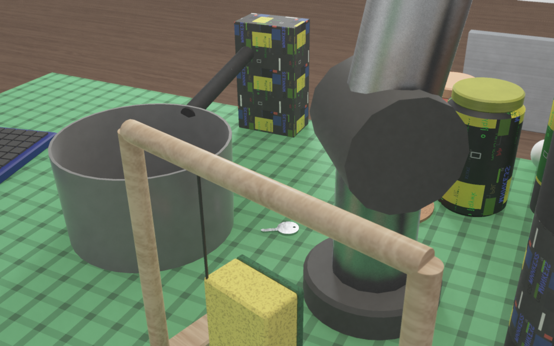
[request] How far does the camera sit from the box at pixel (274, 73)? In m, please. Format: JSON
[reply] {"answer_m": 0.89}
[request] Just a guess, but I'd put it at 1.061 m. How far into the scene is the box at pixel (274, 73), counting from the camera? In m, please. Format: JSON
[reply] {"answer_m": 0.89}
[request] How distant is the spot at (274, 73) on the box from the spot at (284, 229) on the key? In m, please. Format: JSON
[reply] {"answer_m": 0.289}
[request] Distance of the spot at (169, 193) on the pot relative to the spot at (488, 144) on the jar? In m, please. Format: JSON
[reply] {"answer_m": 0.357}
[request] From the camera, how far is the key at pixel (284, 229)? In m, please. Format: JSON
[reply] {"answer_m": 0.698}
